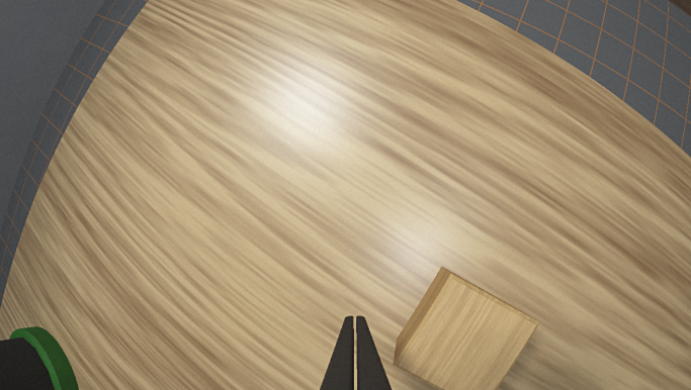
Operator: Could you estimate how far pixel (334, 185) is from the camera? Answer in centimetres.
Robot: 18.1 cm
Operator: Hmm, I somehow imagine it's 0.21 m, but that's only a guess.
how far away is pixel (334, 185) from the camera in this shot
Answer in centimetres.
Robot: 18.1 cm
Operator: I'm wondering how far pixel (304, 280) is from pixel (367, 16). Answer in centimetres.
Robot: 14.9 cm
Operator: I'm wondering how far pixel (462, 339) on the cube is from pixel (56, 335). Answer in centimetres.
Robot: 28.4 cm
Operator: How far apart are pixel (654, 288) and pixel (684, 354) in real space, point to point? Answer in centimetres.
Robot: 5.5 cm
